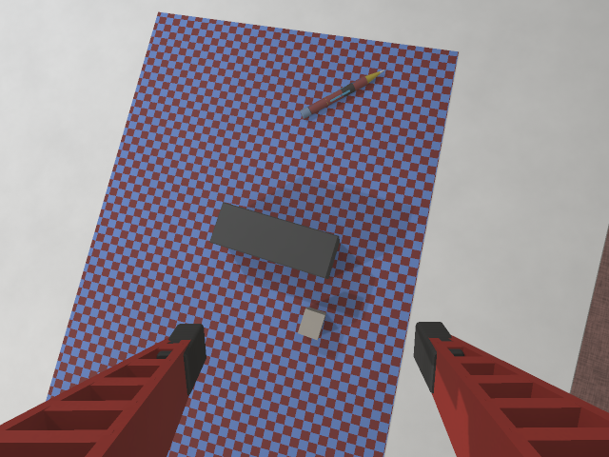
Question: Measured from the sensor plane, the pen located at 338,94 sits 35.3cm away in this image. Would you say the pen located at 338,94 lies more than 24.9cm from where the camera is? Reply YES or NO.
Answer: YES

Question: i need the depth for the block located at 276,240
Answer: 30.1cm

